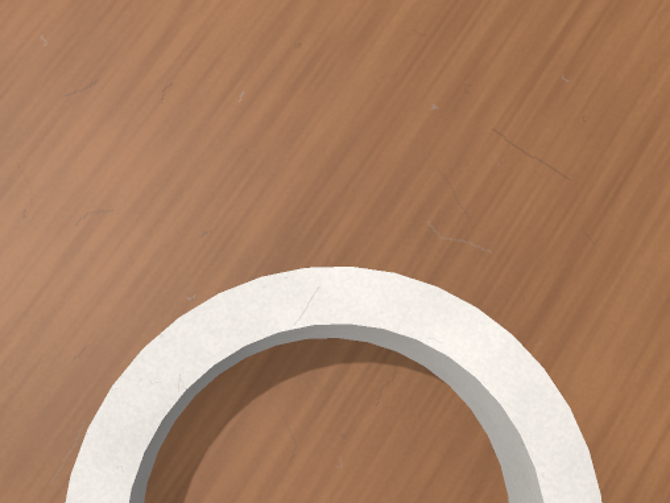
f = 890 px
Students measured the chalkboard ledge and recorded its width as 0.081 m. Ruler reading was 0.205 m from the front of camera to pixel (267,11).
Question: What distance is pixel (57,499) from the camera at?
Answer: The depth is 0.179 m.

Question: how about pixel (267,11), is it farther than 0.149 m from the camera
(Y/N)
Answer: Y

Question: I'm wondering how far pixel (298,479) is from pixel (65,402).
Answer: It comes to 0.051 m.

